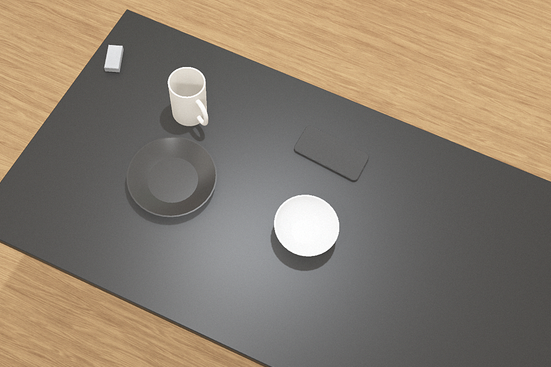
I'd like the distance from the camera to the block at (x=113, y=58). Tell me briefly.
The block at (x=113, y=58) is at a depth of 1.353 m.
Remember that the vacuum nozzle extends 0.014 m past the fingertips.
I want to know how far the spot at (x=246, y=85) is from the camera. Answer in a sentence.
Along the camera's viewing axis, the spot at (x=246, y=85) is 1.37 m out.
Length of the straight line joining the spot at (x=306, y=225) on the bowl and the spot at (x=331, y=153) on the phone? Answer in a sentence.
The Euclidean distance from the spot at (x=306, y=225) on the bowl to the spot at (x=331, y=153) on the phone measures 0.182 m.
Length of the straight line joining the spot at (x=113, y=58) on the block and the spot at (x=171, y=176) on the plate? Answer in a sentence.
The direct distance between the spot at (x=113, y=58) on the block and the spot at (x=171, y=176) on the plate works out to 0.331 m.
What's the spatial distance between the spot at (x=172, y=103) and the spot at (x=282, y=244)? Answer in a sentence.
The spot at (x=172, y=103) and the spot at (x=282, y=244) are 0.389 m apart.
